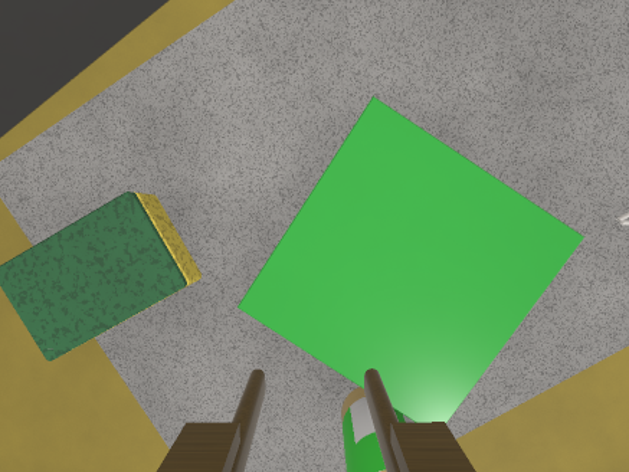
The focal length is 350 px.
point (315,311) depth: 20 centimeters
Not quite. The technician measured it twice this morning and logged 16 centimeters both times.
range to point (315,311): 16 centimeters
